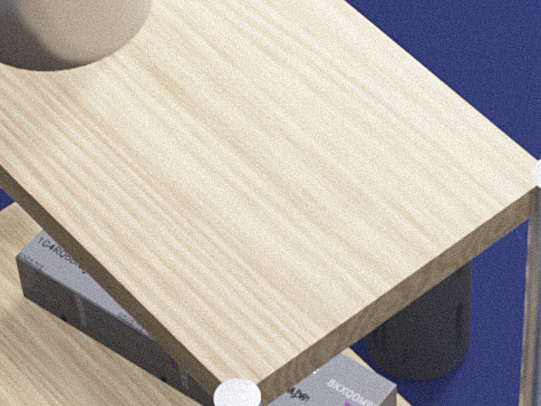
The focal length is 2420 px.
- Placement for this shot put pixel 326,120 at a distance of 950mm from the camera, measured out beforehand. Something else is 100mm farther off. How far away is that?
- 1050mm
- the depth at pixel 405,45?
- 1675mm
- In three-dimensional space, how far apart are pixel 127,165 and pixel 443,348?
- 564mm
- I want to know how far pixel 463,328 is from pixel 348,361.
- 343mm
